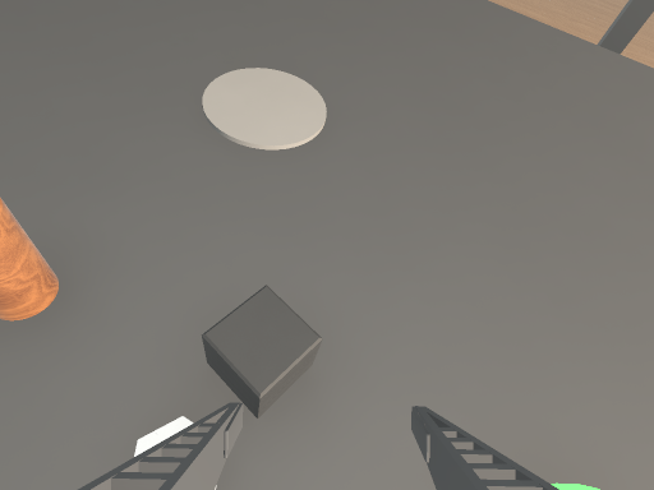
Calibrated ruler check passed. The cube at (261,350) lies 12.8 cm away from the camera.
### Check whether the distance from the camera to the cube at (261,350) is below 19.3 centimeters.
yep

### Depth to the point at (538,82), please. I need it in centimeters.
~31 centimeters

